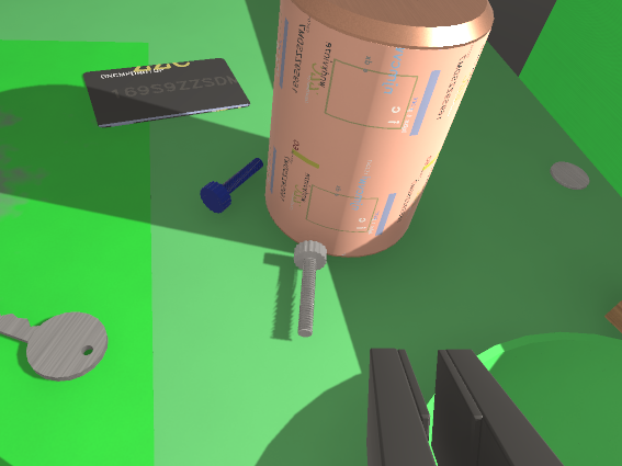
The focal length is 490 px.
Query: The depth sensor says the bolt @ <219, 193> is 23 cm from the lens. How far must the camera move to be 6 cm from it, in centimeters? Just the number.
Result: 17
